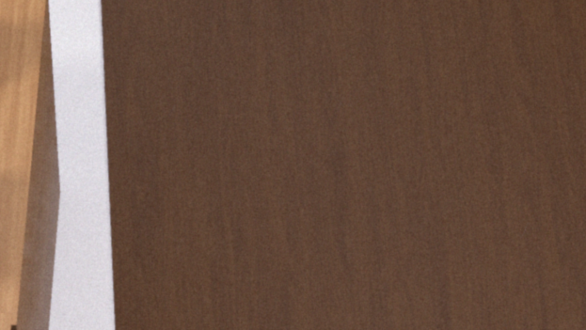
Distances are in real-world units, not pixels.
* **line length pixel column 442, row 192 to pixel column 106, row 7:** 42 cm
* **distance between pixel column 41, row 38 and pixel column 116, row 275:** 133 cm
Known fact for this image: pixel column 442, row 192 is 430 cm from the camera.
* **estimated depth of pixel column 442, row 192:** 430 cm
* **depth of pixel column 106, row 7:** 445 cm
